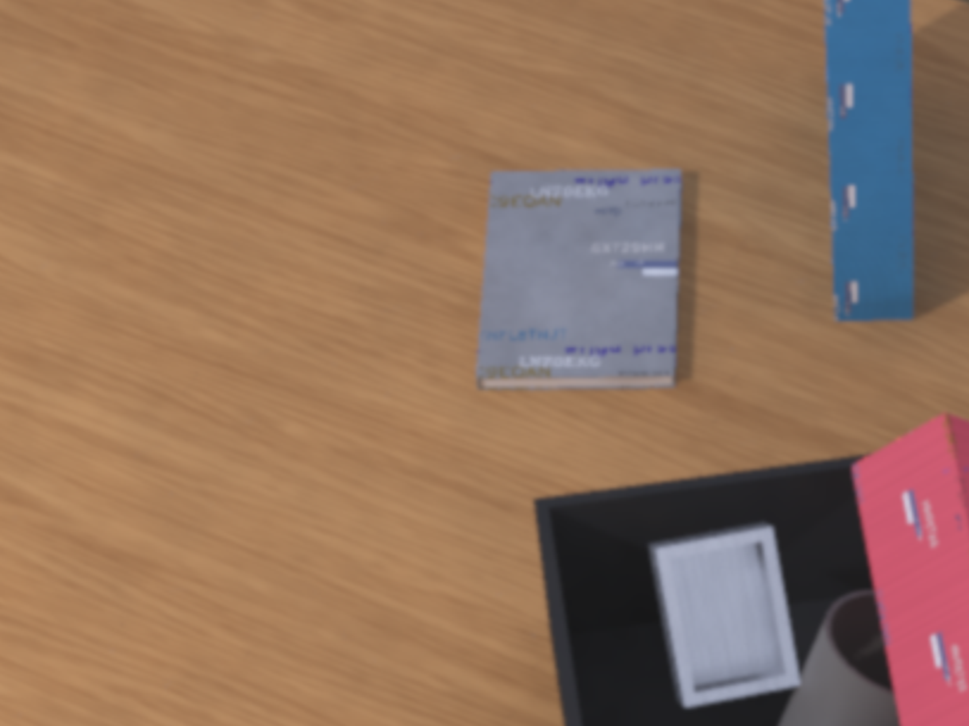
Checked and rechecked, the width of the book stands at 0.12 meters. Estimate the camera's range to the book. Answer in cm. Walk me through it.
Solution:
Actual span = 12.0 cm (given)
Endpoints: (484, 279), (677, 279)
Apparent span = 677 - 484 = 193 px
Focal length ≈ 4040 px
Depth = focal length × actual span / apparent span = 4040 × 12.0 / 193 = 251.2 cm
